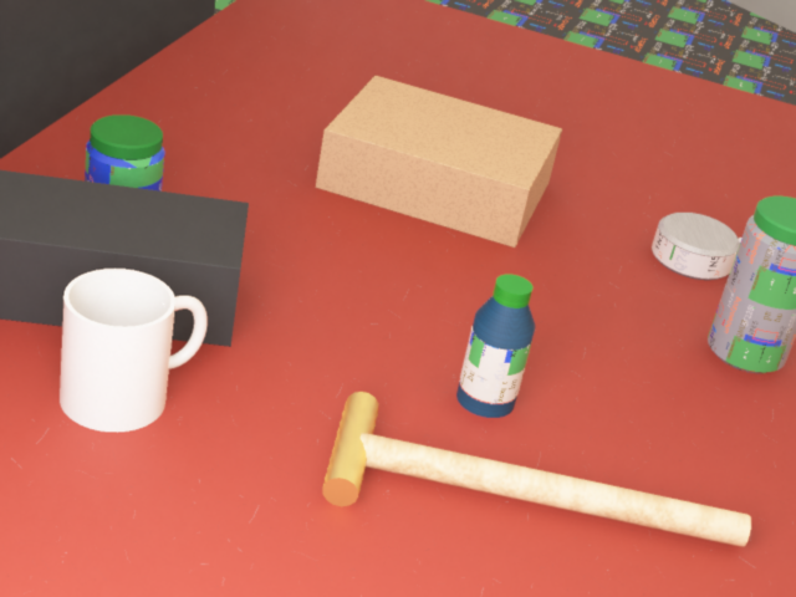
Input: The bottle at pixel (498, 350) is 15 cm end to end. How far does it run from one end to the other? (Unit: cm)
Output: 15 cm
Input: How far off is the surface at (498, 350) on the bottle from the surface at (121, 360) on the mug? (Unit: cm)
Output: About 36.4 cm
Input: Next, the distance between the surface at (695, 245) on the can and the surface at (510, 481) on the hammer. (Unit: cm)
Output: About 54.5 cm
